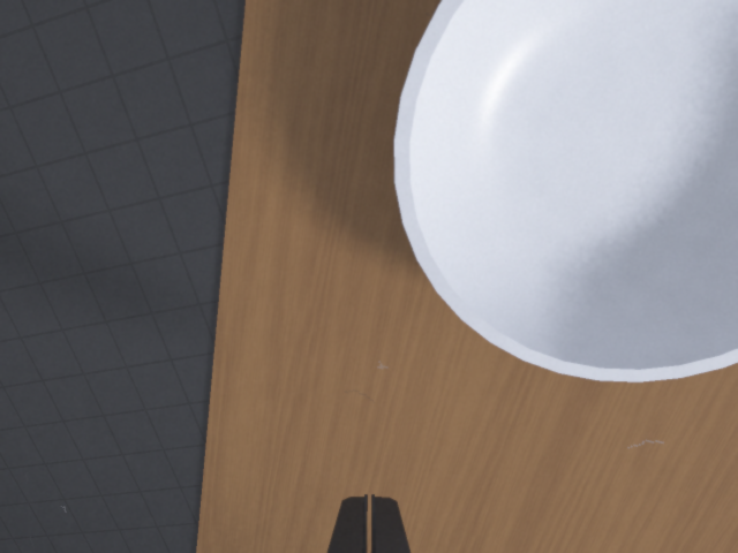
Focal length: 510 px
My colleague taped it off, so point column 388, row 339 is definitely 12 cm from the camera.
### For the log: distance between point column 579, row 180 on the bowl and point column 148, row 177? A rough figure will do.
9 cm

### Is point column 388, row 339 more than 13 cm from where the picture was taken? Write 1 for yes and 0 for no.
0

